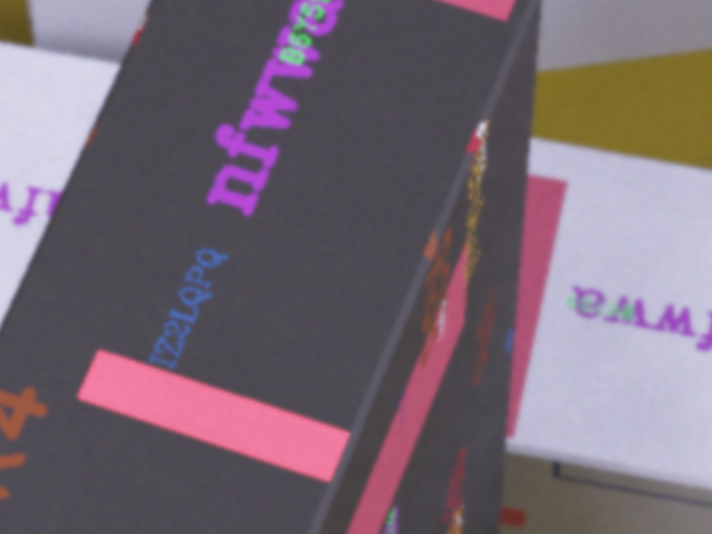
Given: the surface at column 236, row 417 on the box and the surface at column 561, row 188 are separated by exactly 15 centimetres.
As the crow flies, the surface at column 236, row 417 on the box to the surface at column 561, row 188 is 15 centimetres.
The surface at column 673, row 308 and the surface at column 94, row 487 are 15.2 centimetres apart.
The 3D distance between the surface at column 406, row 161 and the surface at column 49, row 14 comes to 15.7 centimetres.
